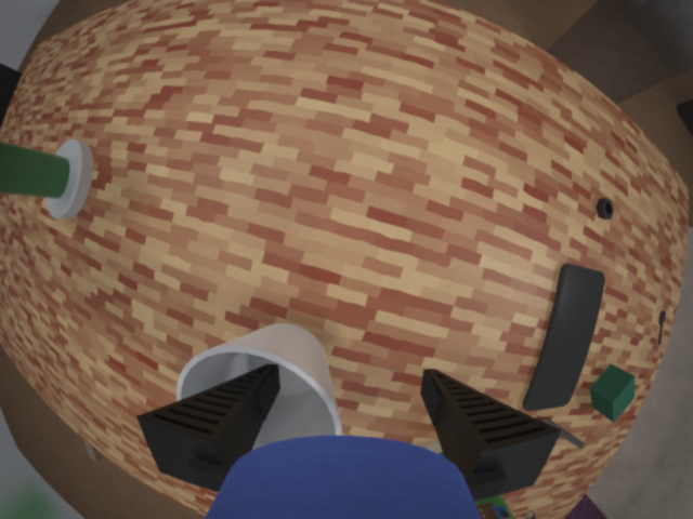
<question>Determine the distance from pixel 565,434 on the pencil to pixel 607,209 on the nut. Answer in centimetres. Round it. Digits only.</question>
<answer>25</answer>
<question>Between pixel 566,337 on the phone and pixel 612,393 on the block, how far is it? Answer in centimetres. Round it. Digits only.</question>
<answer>11</answer>
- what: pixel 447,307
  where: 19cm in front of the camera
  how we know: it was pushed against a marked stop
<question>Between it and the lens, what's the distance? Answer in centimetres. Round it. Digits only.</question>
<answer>19</answer>
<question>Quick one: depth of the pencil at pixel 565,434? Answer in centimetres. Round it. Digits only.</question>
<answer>19</answer>
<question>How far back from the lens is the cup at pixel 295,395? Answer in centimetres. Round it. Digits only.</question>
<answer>19</answer>
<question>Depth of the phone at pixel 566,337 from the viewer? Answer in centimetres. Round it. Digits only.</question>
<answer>18</answer>
